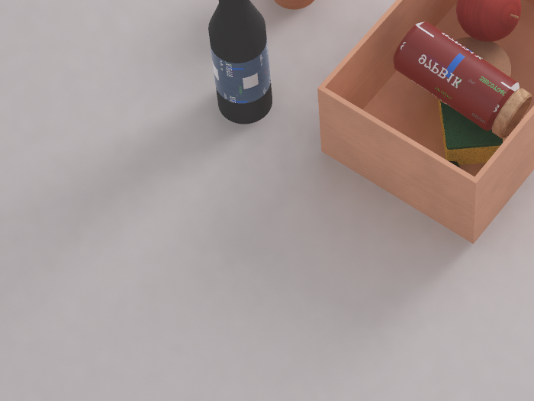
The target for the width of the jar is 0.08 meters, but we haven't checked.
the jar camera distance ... 2.32 meters
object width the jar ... 0.06 meters
